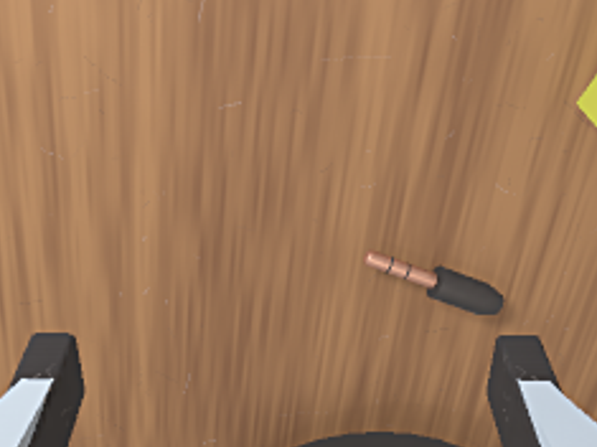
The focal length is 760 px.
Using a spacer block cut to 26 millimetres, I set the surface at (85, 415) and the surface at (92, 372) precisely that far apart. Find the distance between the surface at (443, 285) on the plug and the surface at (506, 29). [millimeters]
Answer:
approximately 98 millimetres
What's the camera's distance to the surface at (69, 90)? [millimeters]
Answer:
approximately 256 millimetres
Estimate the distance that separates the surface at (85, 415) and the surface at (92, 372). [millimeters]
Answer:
26 millimetres
